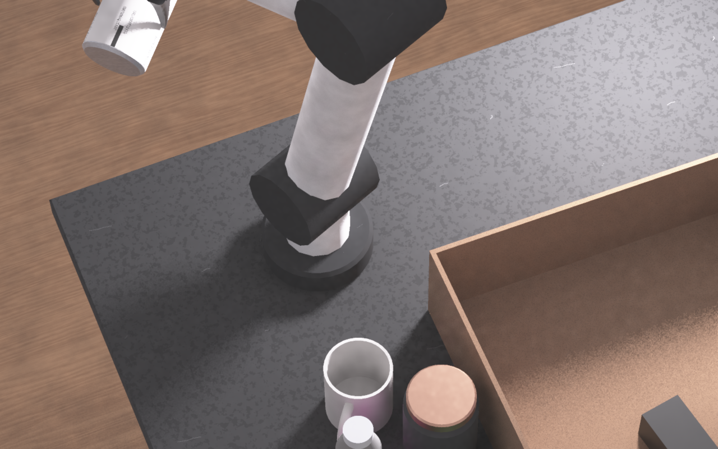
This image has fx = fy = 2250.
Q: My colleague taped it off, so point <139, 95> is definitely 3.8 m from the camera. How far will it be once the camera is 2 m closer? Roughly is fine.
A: 1.8 m
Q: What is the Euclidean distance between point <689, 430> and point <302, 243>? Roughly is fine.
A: ~0.5 m
